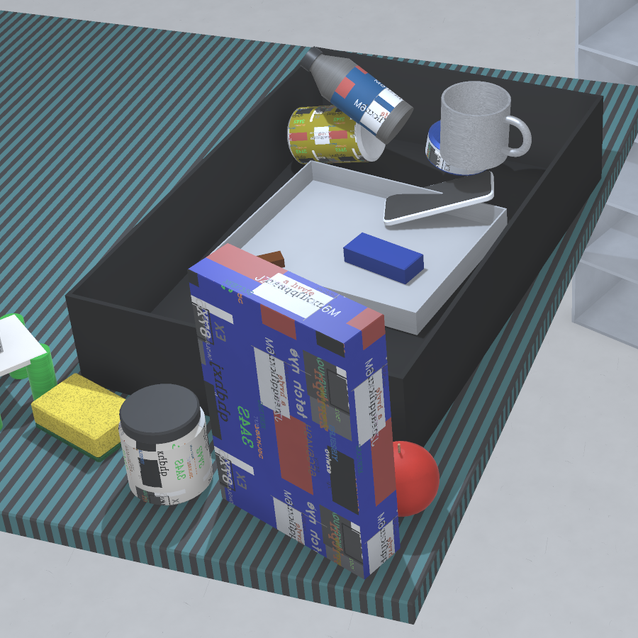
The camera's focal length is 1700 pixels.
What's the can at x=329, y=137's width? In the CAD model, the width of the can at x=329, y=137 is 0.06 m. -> 0.06 m
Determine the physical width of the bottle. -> 0.05 m
